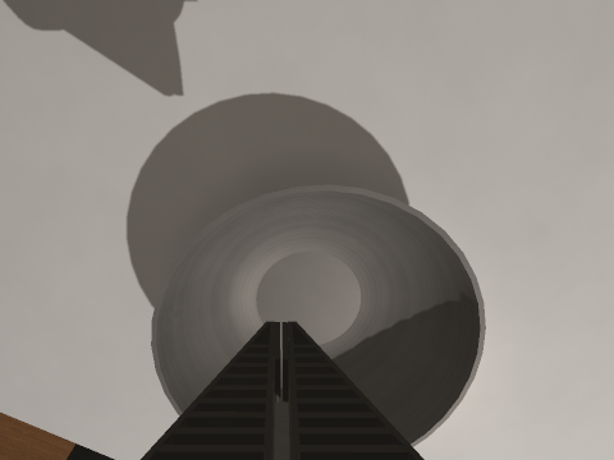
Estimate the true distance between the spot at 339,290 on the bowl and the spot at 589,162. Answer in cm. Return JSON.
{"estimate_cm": 18.2}
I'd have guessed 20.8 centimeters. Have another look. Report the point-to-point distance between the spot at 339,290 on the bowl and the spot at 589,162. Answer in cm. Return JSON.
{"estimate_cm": 18.2}
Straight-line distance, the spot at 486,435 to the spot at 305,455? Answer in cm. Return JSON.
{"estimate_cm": 30.6}
